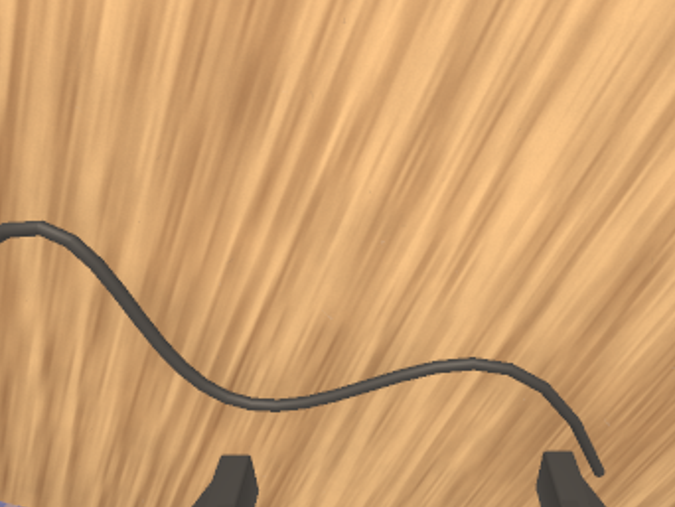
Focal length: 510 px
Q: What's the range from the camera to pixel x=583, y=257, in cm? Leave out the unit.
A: 20.4
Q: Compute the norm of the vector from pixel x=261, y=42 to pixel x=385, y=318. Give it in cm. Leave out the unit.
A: 11.8
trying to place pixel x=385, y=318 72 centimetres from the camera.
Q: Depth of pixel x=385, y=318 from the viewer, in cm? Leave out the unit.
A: 22.7
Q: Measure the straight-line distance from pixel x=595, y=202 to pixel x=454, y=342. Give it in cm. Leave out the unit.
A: 8.5
